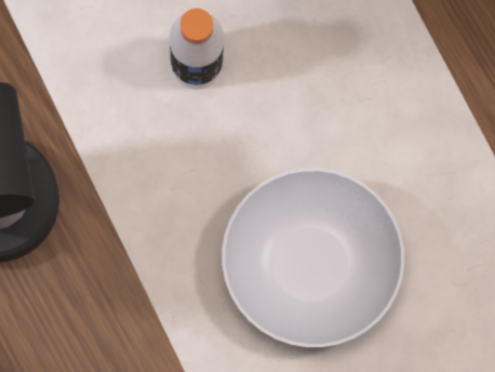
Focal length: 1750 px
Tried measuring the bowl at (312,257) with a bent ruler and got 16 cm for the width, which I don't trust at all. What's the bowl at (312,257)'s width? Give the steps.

Depth ≈ 162.5 cm
Edge pixels: (222, 257), (403, 257)
Apparent span = 403 - 222 = 181 px
True span = depth * apparent span / focal length = 162.5 * 181 / 1750 = 16.8 cm
